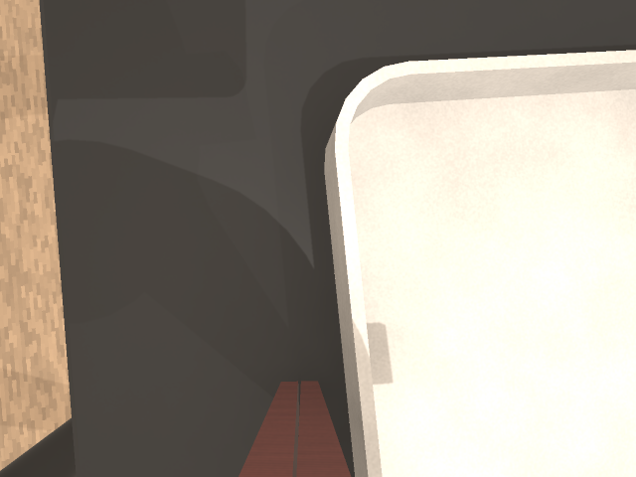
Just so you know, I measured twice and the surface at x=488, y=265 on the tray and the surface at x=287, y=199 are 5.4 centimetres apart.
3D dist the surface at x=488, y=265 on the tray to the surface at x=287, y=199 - 5.4 centimetres
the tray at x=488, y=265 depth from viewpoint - 10.4 centimetres
